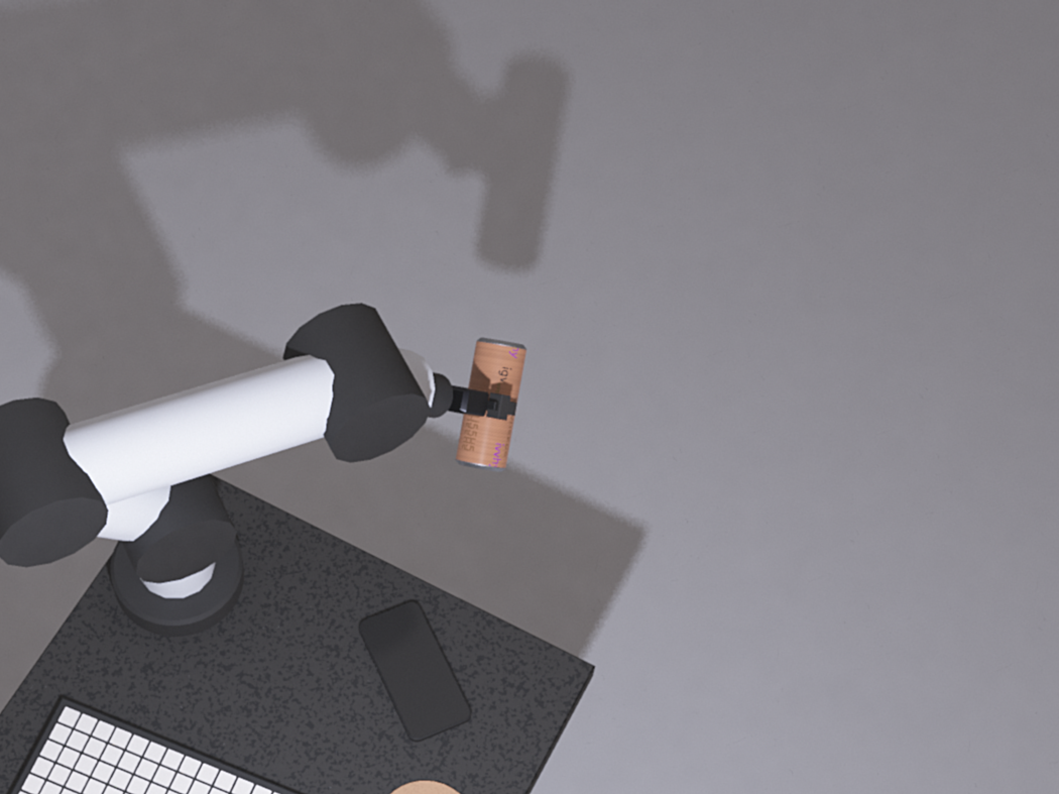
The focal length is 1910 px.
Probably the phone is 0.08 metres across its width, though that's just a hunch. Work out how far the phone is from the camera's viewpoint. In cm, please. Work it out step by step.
Real span ~ 6.8 cm
Endpoints: (385, 685), (445, 656)
Span in the image = sqrt((445 - 385)**2 + (685 - 656)**2) = 67 px
Depth = focal length * real span / span in the image = 1910 * 6.8 / 67 = 193.9 cm
